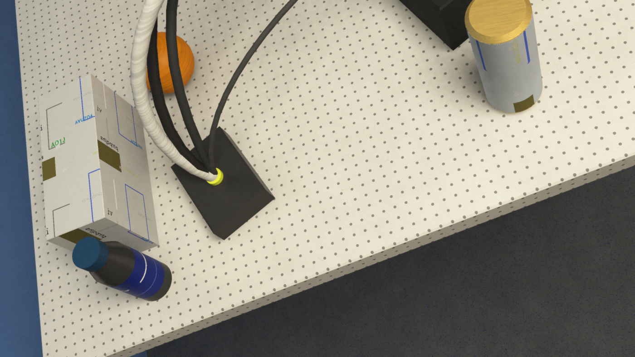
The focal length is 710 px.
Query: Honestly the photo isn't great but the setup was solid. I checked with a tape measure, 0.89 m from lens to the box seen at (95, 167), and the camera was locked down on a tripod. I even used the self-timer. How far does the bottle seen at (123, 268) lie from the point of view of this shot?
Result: It's 0.844 m away.
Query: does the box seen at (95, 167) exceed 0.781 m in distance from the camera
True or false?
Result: True
